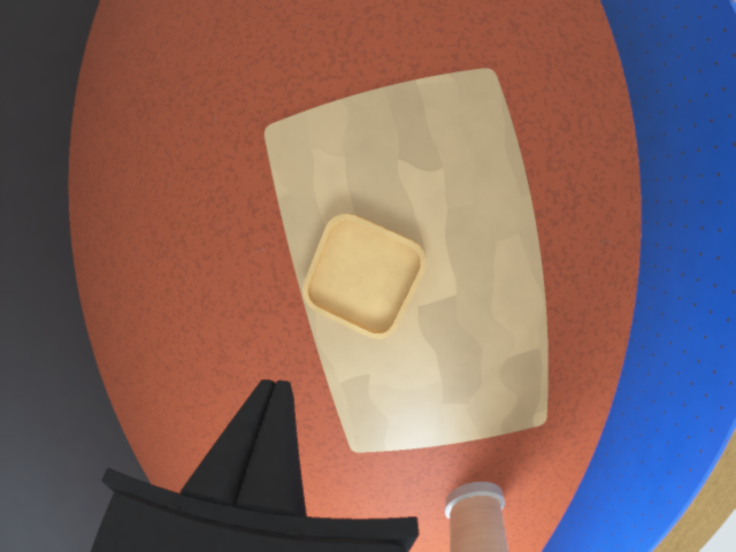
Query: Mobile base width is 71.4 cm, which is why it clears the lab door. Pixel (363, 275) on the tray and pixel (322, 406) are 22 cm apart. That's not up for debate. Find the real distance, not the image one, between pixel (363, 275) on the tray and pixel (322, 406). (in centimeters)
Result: 22 cm
